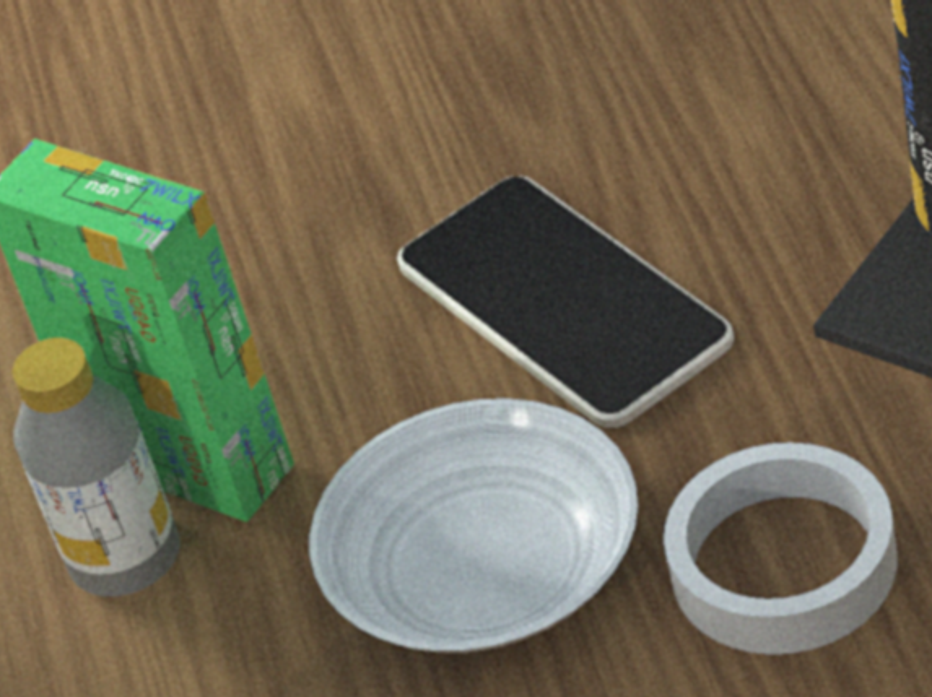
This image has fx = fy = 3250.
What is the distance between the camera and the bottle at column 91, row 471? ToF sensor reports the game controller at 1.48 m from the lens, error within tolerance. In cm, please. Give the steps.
Real size ~ 4.9 cm
Edges: (32, 489), (144, 443)
Size in pixels = sqrt((144 - 32)**2 + (489 - 443)**2) = 121 px
Distance from the camera = focal length * real size / size in pixels = 3250 * 4.9 / 121 = 131.6 cm
